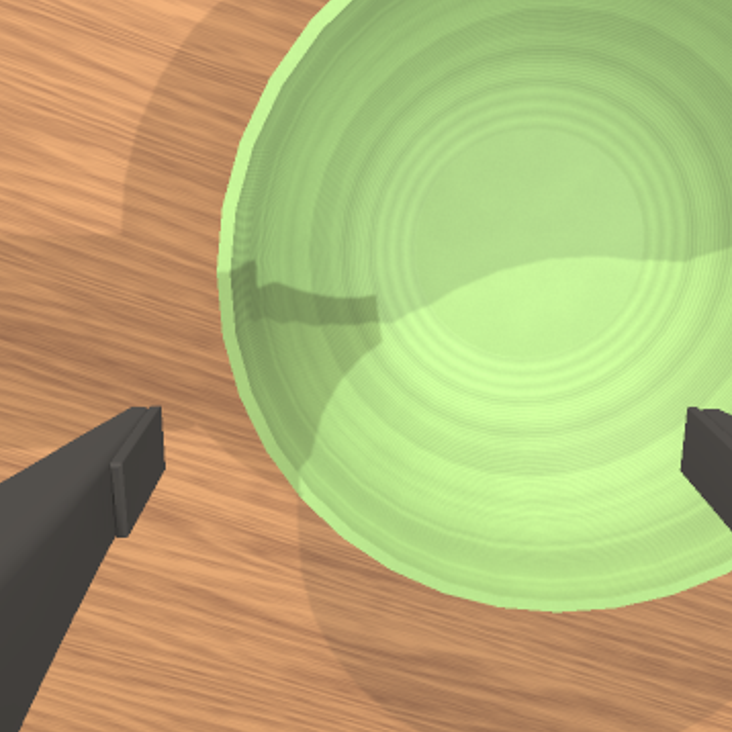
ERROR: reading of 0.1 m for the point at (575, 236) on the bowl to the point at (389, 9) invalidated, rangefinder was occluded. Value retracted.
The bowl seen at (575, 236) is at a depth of 0.219 m.
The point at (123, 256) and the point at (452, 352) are 0.104 m apart.
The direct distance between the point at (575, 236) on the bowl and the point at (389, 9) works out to 0.091 m.
